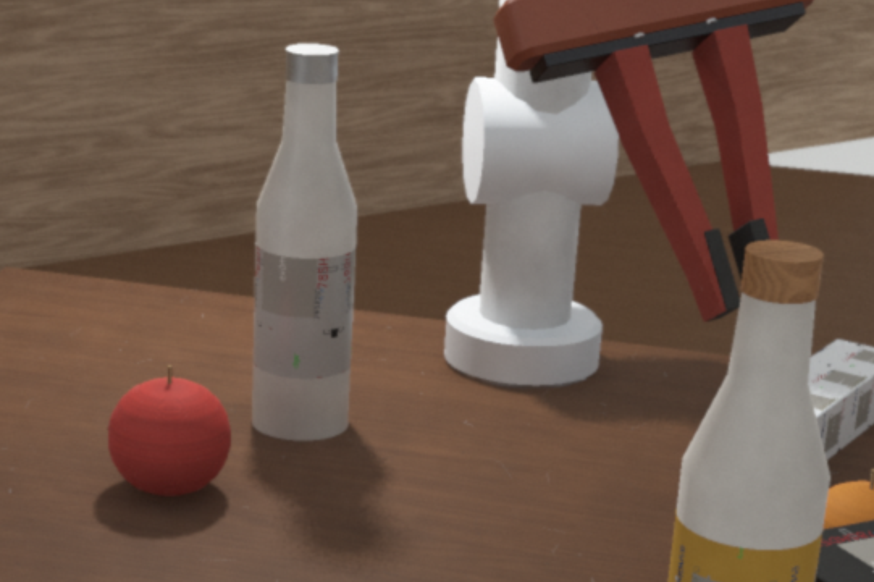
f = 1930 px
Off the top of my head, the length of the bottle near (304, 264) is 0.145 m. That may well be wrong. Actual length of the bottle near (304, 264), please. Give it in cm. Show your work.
Depth ≈ 113.2 cm
Edges: (298, 438), (313, 46)
Span in the image = √((313 − 298)² + (438 − 46)²) = 392 px
Actual span = depth × span in the image ÷ focal length = 113.2 × 392 ÷ 1930 = 23.0 cm
